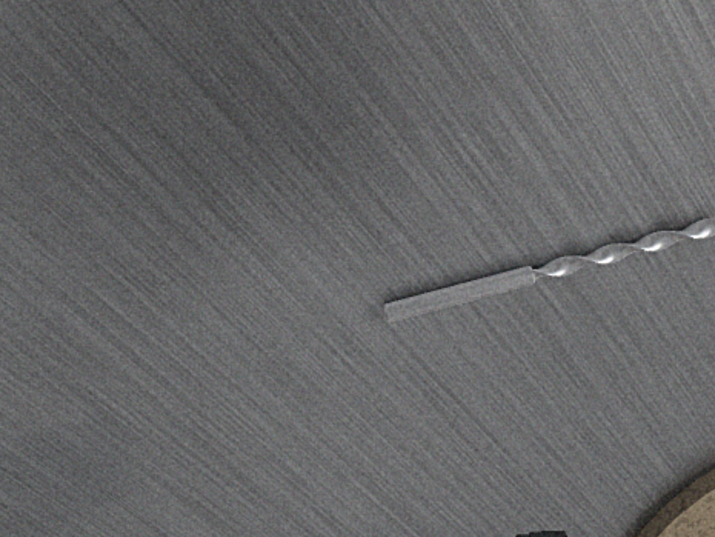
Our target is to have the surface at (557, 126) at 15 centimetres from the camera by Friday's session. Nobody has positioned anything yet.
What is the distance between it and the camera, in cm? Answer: 13 centimetres
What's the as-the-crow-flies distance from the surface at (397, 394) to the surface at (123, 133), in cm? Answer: 6.4 centimetres
